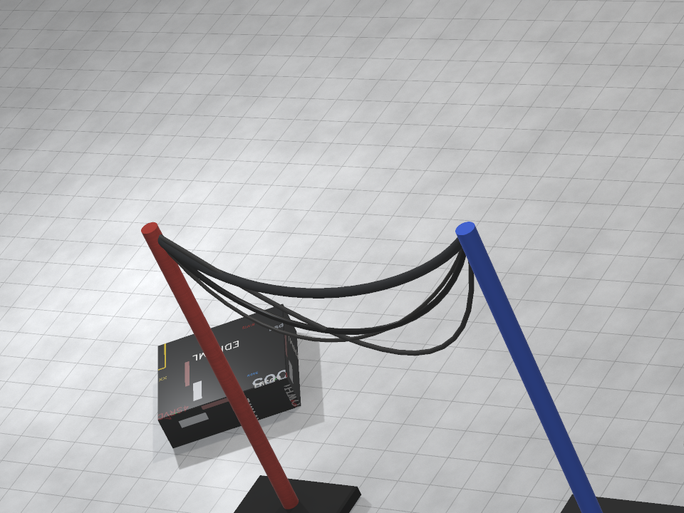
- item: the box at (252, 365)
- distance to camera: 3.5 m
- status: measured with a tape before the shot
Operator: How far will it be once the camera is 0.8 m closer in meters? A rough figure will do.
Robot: 2.7 m.
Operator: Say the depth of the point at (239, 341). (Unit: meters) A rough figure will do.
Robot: 3.5 m.
